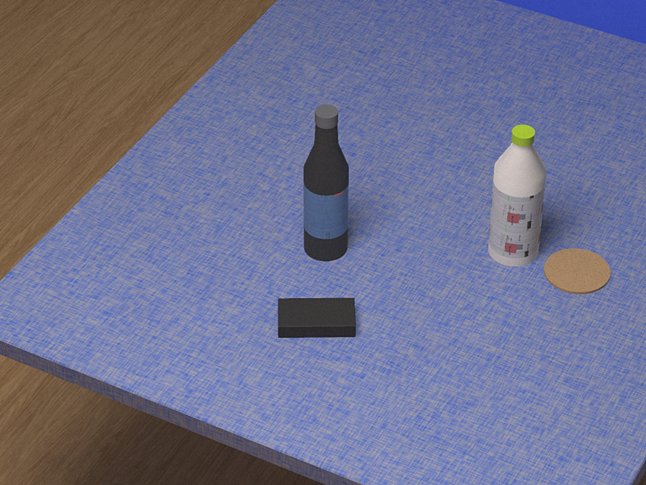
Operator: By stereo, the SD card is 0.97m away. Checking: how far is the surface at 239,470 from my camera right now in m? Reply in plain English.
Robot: About 3.26m from the camera.
